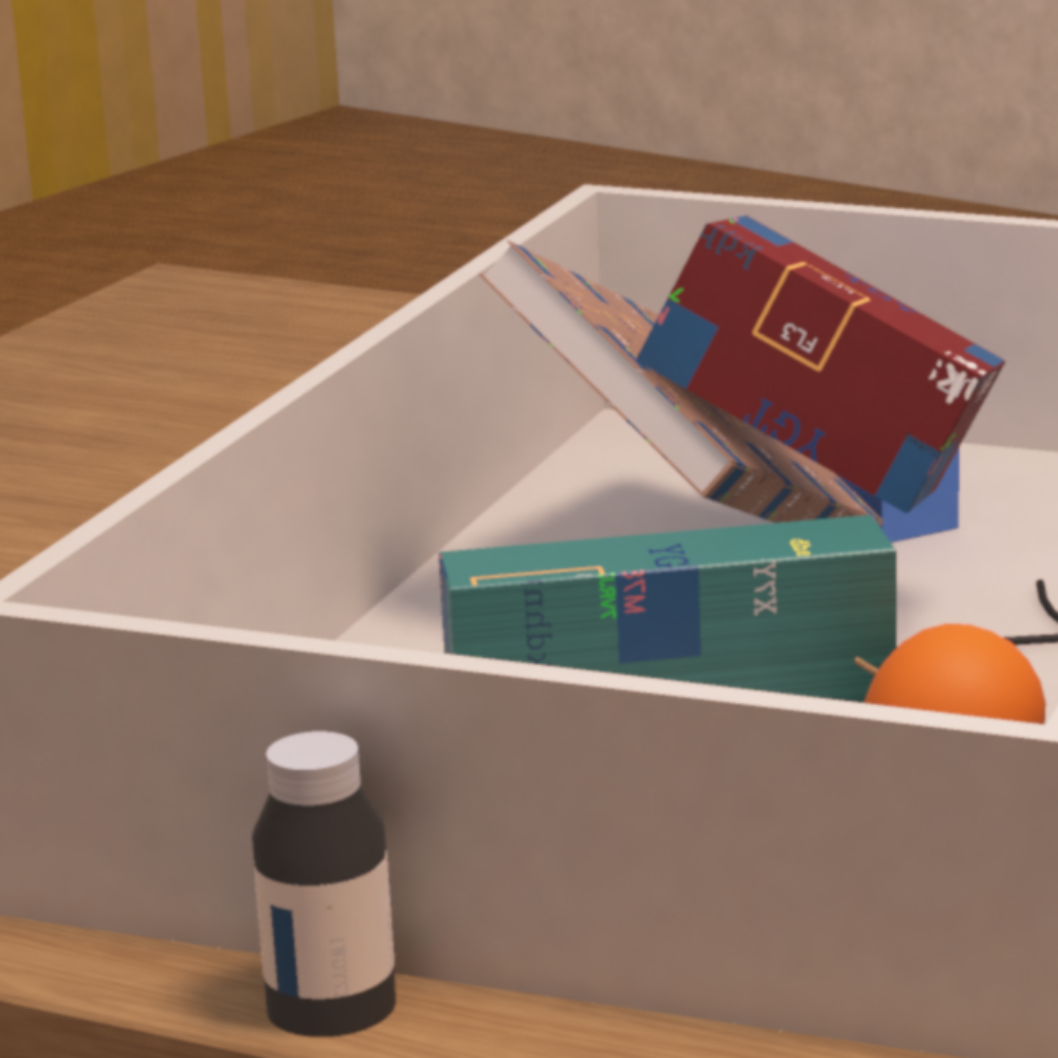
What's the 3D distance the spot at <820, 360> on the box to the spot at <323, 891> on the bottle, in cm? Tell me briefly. Straight line: 35.4 cm.
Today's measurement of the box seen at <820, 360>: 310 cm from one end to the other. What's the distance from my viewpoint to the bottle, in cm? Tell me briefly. Roughly 106.9 cm.
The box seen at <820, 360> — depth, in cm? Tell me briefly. Looks like 131.6 cm.
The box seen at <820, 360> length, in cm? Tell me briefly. 310 cm can't be right. It looks like about 13.4 cm.
